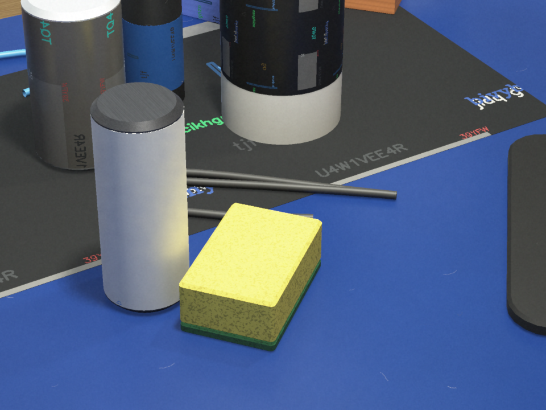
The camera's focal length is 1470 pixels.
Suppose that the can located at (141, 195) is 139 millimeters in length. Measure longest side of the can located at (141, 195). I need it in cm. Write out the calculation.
Actual size = 13.9 cm, as given
There's nothing to calculate: the length is 13.9 cm.
